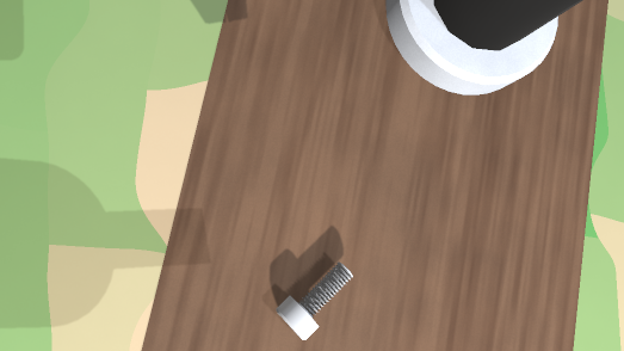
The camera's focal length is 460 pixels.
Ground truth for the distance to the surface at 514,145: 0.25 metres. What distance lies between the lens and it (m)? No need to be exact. 0.25
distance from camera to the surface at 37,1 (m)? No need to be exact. 0.21
